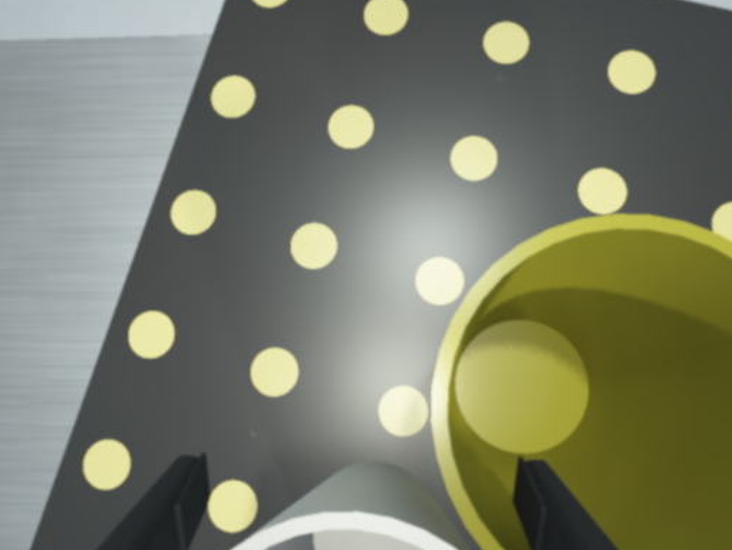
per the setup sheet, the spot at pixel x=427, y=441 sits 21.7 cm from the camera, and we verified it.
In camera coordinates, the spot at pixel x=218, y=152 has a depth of 24.6 cm.
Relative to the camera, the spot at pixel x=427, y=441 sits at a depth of 21.7 cm.
